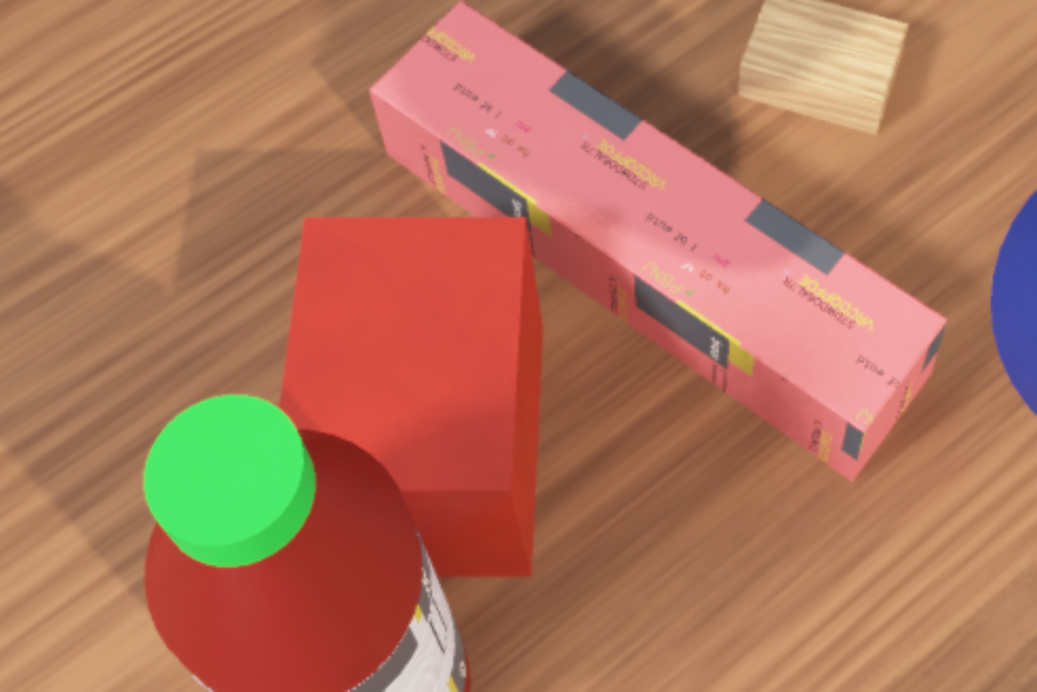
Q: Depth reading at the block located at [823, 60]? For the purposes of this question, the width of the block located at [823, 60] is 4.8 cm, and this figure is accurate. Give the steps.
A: Physical size = 4.8 cm (from the question)
Edges: (752, 39), (892, 79)
Size in pixels = sqrt((892 - 752)^2 + (79 - 39)^2) = 146 px
Focal length: about 1720 px
Distance = focal length * physical size / size in pixels = 1720 * 4.8 / 146 = 56.5 cm
